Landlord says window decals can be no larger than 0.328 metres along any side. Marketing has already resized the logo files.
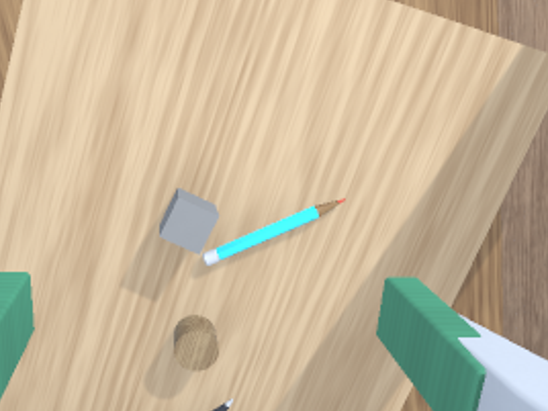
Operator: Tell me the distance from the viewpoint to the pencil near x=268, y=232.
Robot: About 0.321 metres
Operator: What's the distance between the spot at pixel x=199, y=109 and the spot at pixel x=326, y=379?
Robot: About 0.222 metres
